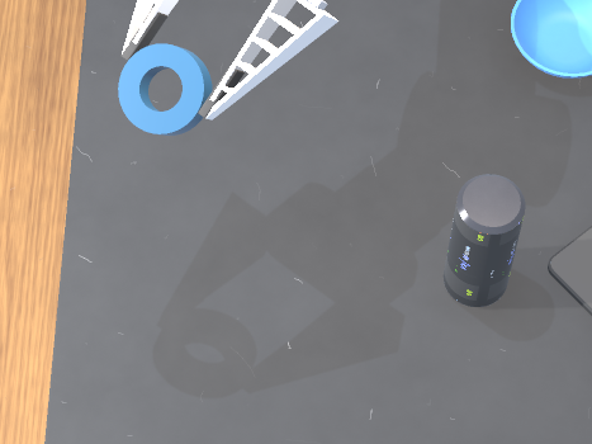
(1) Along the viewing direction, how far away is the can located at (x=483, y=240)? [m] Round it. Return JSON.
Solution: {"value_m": 1.8}
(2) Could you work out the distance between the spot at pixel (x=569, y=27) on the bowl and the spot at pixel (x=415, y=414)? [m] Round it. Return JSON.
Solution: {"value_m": 0.4}
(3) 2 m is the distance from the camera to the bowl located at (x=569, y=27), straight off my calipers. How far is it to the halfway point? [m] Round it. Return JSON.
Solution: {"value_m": 1}
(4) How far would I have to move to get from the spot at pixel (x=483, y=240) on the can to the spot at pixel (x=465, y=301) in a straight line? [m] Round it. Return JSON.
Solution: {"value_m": 0.1}
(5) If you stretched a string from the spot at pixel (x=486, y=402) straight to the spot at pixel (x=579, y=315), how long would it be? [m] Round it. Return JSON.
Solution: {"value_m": 0.1}
